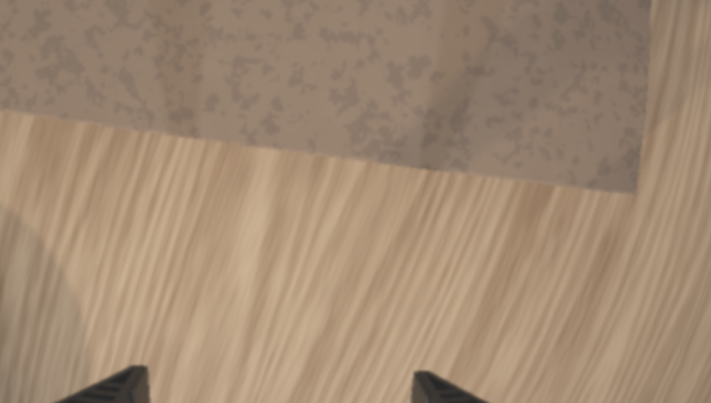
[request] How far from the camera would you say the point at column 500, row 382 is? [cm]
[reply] 21.1cm
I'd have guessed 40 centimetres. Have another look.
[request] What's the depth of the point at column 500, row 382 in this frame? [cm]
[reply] 21.1cm
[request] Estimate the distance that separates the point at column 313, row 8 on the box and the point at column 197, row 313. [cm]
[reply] 11.5cm
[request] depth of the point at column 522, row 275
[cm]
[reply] 20.5cm
